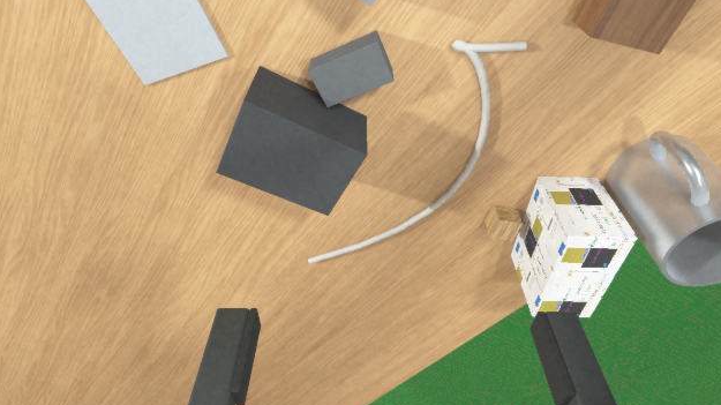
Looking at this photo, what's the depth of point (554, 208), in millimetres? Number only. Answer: 351
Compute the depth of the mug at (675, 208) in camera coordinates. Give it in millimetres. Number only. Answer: 308
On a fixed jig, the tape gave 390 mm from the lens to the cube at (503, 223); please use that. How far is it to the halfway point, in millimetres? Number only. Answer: 195
